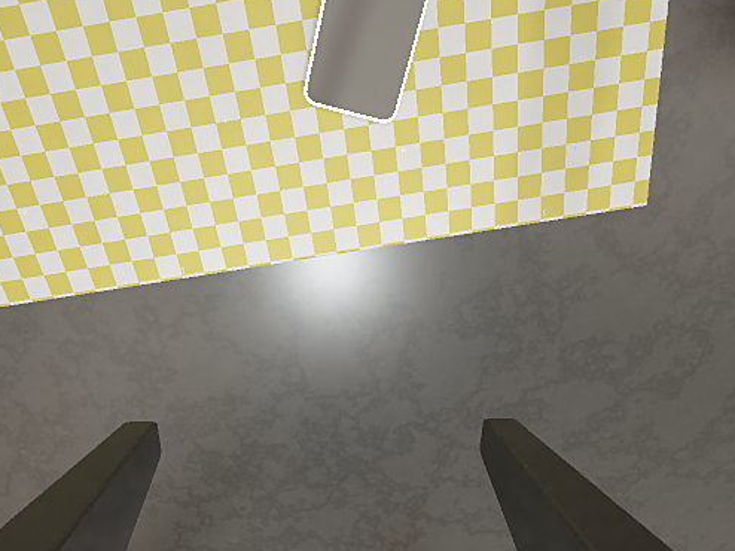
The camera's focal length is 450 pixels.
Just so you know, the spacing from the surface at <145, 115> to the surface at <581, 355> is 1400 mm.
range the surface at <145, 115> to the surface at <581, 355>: 1400 mm.
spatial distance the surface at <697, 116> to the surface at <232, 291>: 1249 mm.
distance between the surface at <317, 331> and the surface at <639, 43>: 1057 mm.
